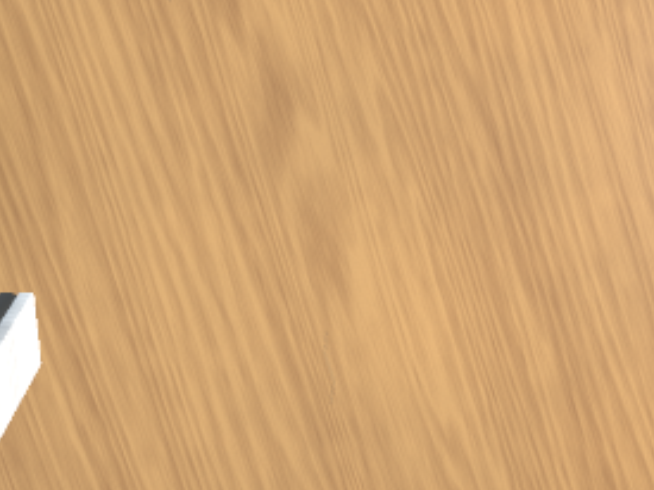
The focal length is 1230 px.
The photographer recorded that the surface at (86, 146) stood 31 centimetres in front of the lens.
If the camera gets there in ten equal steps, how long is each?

3.1 centimetres

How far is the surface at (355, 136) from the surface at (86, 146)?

6.9 centimetres

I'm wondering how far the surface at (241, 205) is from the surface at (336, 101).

3.7 centimetres

